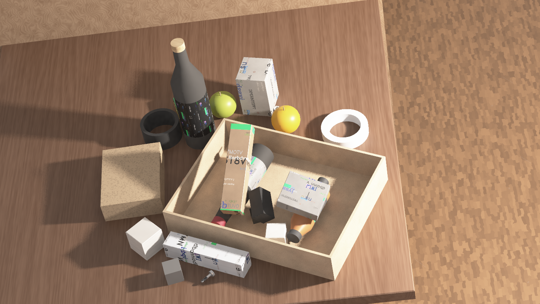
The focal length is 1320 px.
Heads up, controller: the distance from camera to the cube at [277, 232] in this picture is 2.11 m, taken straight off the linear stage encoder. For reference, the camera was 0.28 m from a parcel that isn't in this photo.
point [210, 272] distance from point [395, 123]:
1.09 m
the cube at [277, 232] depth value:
2.11 m
